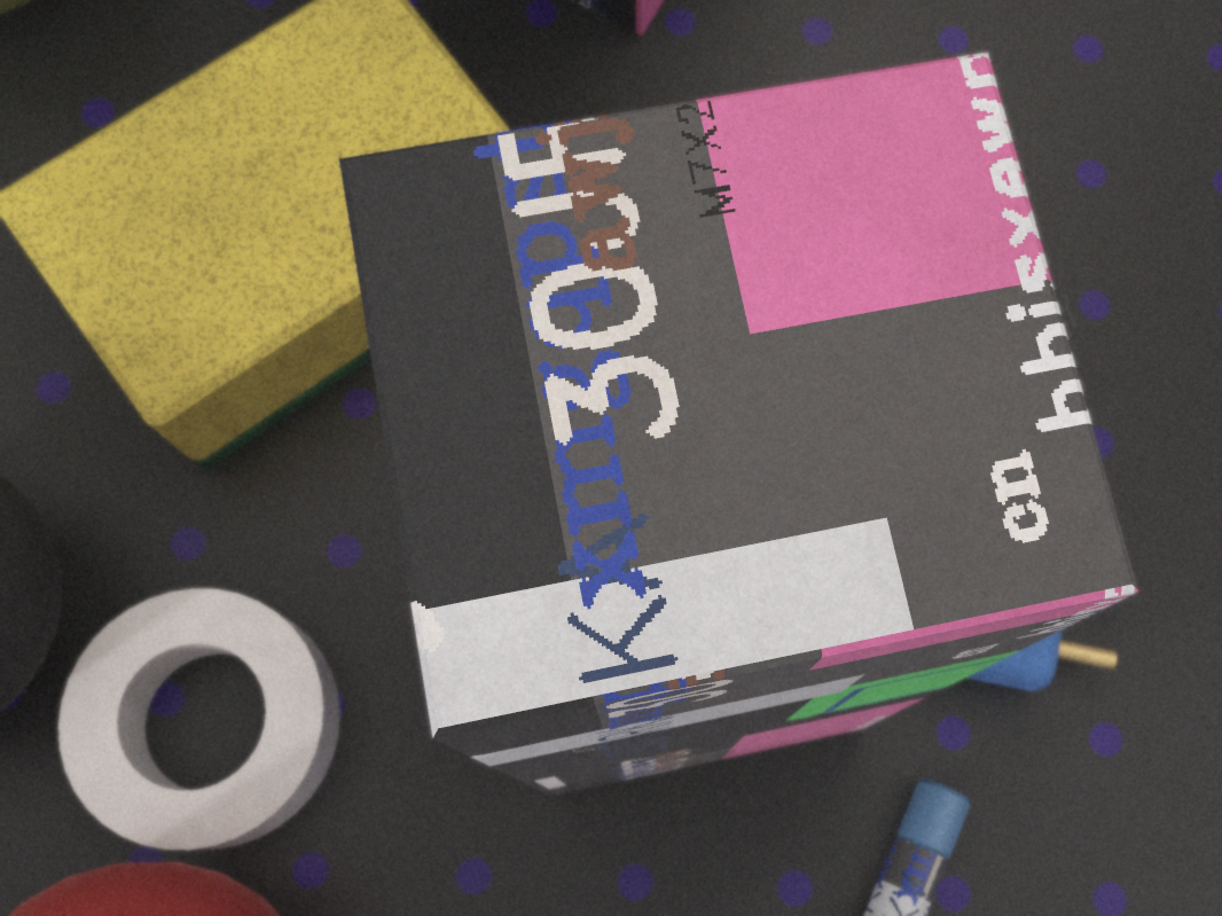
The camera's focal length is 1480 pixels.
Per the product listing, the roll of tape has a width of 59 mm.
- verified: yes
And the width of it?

59 mm

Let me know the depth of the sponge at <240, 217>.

333 mm

